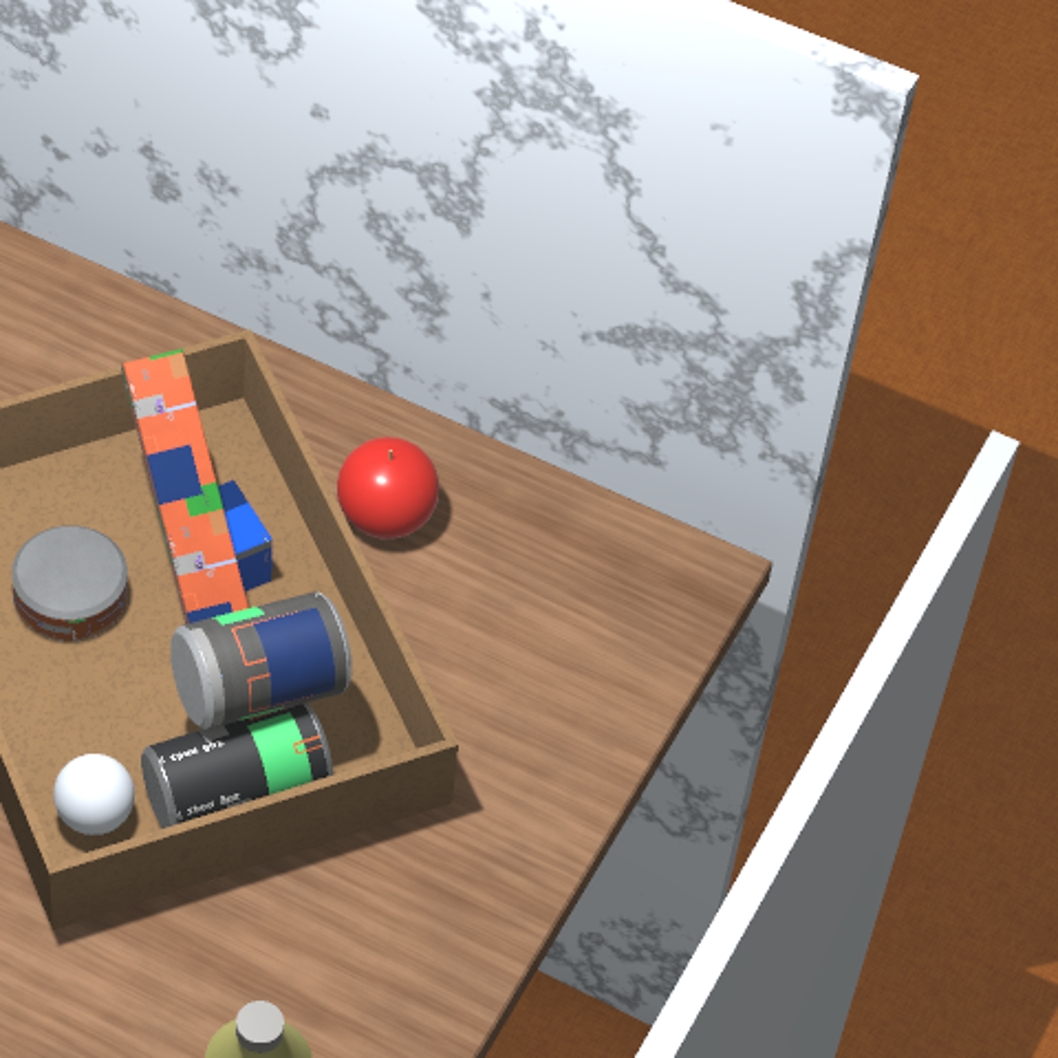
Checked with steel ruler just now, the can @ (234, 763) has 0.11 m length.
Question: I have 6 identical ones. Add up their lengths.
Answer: That would be 0.66 m.

